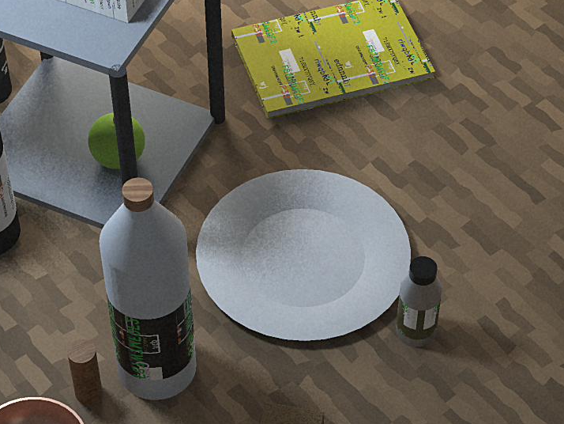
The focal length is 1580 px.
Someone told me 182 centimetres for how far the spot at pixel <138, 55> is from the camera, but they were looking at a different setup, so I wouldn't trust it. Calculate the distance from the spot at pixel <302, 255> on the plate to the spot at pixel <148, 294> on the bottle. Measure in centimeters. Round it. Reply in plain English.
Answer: Straight-line distance, the spot at pixel <302, 255> on the plate to the spot at pixel <148, 294> on the bottle: 32 centimetres.
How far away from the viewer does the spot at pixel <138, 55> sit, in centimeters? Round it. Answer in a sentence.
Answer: Seen from the camera, the spot at pixel <138, 55> lies at a depth of 207 centimetres.
